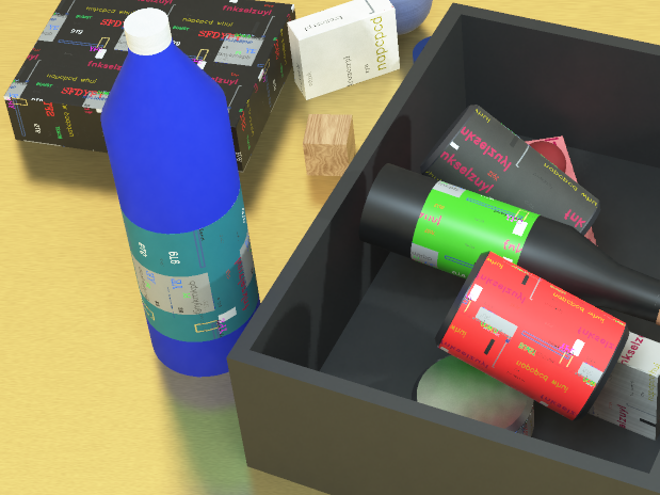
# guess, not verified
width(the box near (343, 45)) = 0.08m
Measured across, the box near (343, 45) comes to 0.09m.
